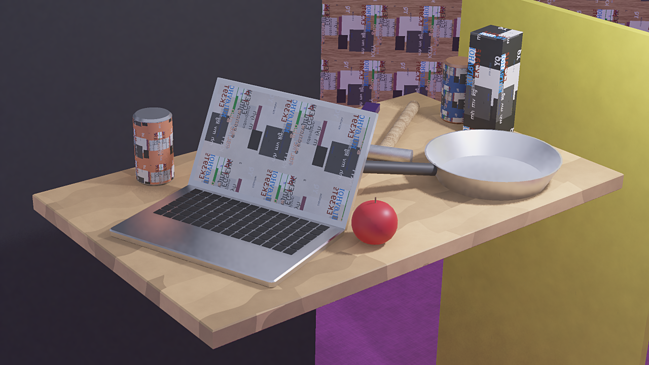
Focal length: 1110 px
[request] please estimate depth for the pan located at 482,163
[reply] That's 6.6 ft.
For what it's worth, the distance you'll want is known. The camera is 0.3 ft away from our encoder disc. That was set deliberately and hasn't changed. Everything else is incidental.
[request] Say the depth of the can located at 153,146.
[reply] Roughly 6.1 ft from the viewpoint.
